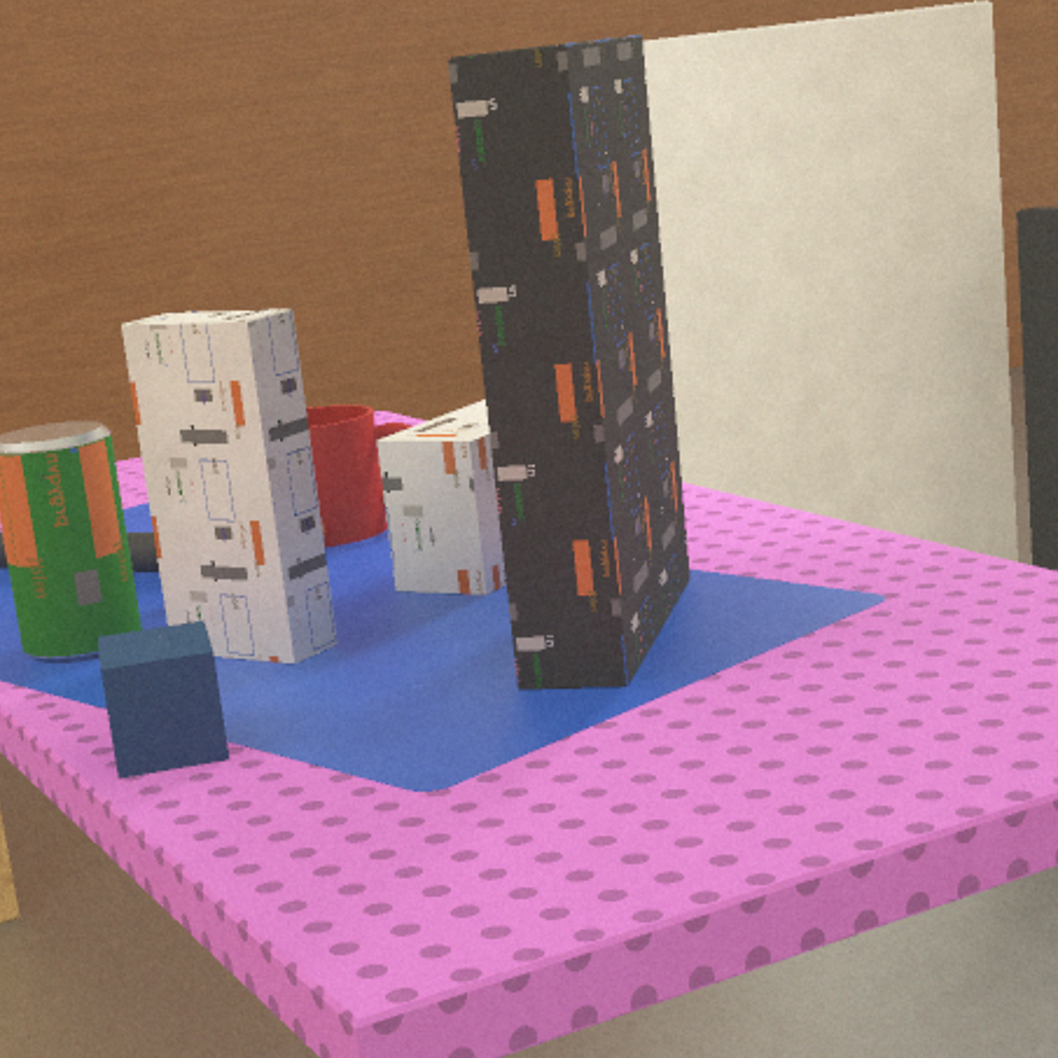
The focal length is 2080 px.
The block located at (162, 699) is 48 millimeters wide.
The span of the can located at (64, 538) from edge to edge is 64 millimeters.
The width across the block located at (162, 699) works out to 48 millimeters.
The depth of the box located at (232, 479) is 1060 millimeters.
